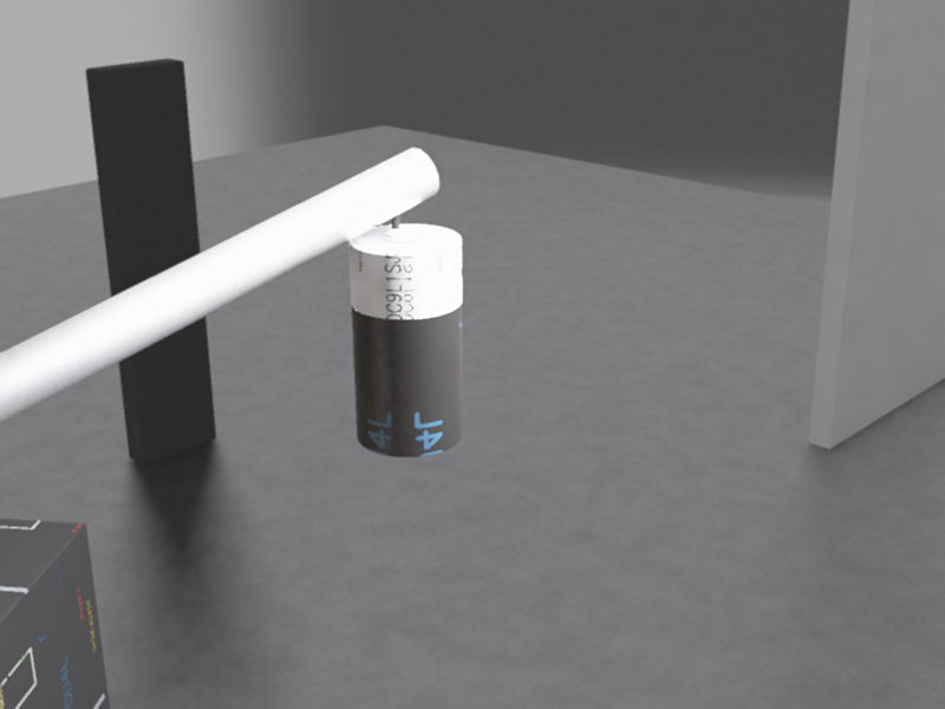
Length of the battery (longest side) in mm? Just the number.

54

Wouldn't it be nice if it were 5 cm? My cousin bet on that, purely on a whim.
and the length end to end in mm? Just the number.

54

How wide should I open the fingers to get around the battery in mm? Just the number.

25

